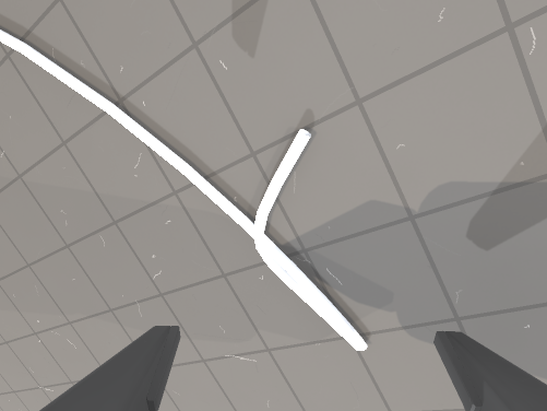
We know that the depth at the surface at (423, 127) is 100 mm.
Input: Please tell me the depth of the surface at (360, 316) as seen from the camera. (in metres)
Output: 0.132 metres
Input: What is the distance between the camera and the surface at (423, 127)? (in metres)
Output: 0.1 metres
